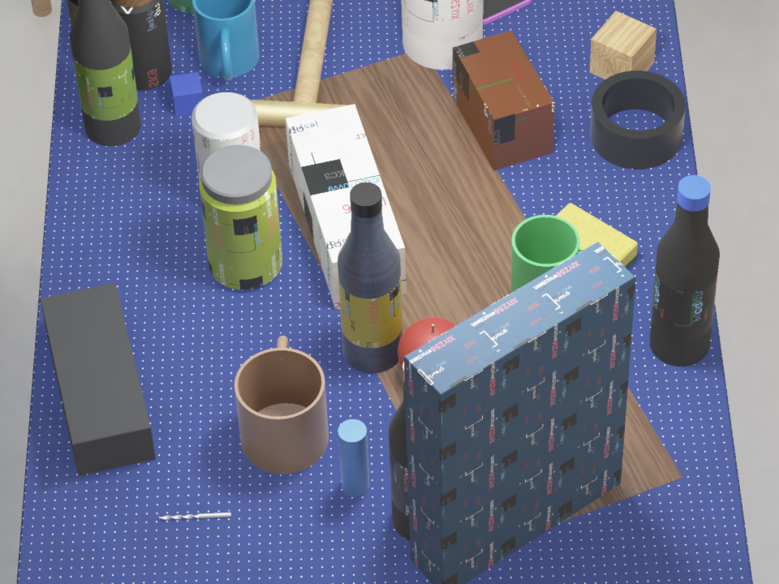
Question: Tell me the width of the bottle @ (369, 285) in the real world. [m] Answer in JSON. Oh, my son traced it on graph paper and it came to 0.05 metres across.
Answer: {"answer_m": 0.05}

